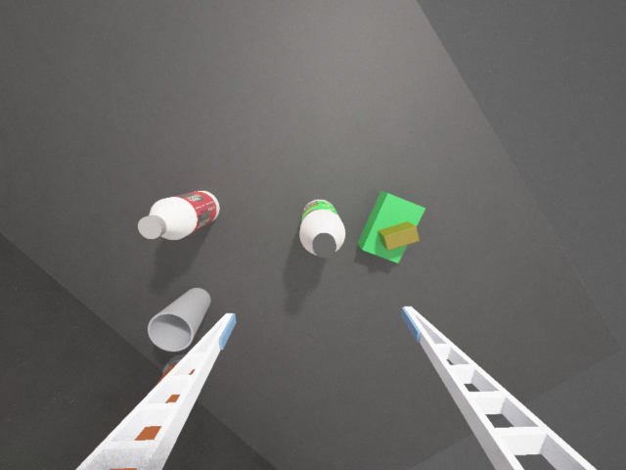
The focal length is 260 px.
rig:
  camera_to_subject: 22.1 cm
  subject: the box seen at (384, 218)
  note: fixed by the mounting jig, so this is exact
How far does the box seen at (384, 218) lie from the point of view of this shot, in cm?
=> 22.1 cm.
